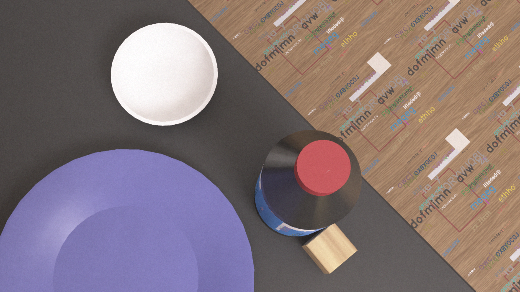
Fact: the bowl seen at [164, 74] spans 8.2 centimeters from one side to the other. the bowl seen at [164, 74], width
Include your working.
True size ≈ 8.2 cm (given)
There's nothing to calculate: the width is 8.2 cm.
